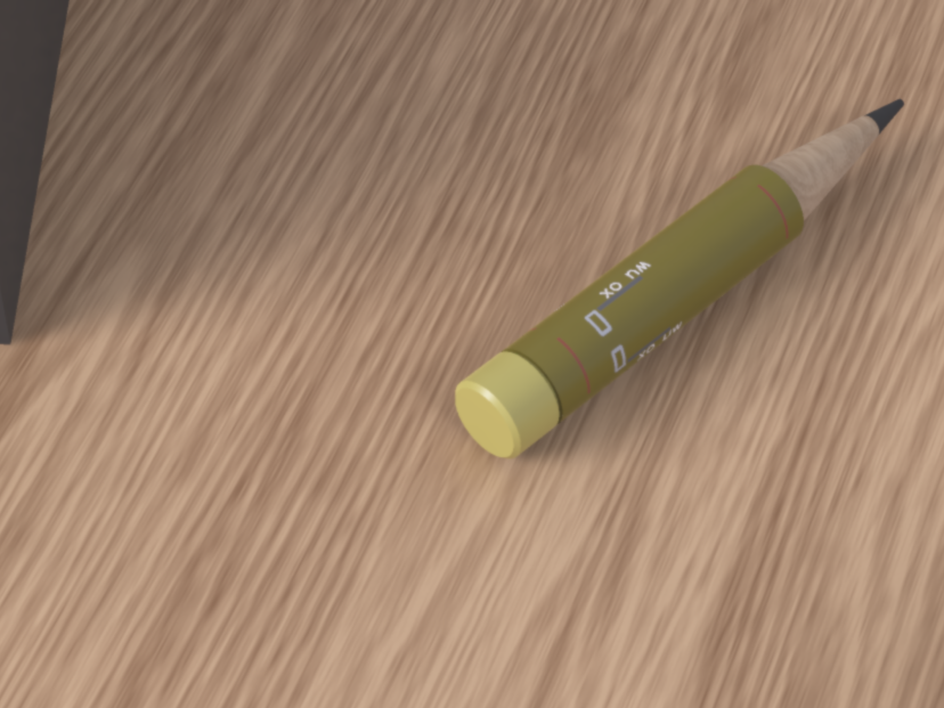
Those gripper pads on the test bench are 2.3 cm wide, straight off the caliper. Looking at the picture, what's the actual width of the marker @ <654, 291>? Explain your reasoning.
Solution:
Distance ~ 56.4 cm
Opposite edges: (659, 232), (713, 302)
Size in pixels = sqrt((713 - 659)**2 + (302 - 232)**2) = 88 px
Focal length ~ 2790 px
Physical size = distance * size in pixels / focal length = 56.4 * 88 / 2790 = 1.8 cm
